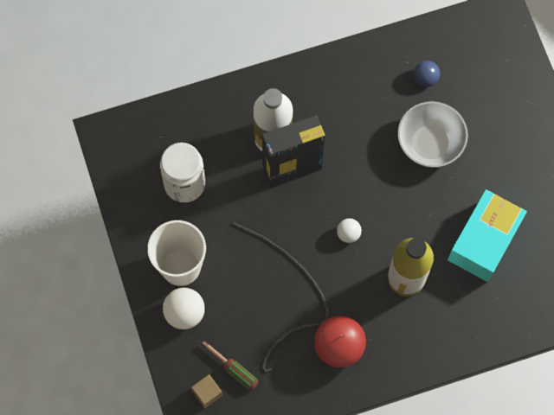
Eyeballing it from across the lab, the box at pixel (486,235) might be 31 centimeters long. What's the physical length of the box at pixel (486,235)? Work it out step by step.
Depth ≈ 241.1 cm
Edge pixels: (467, 270), (505, 201)
Apparent size = sqrt((505 - 467)^2 + (270 - 201)^2) = 79 px
Focal length ≈ 1480 px
Actual size = depth * apparent size / focal length = 241.1 * 79 / 1480 = 12.9 cm
